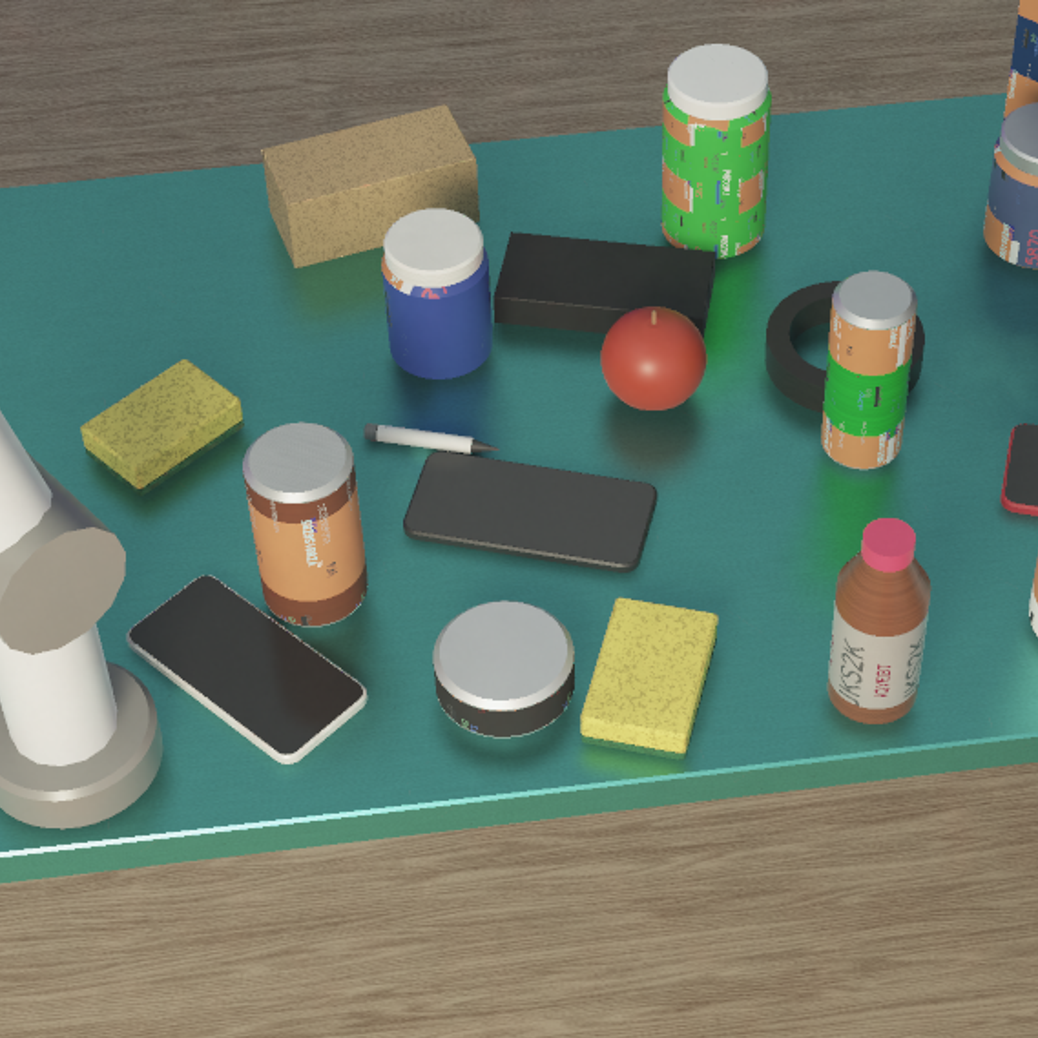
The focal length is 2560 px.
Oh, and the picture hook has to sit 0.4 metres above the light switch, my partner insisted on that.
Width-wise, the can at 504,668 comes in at 0.08 metres.
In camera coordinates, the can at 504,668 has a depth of 1.53 metres.
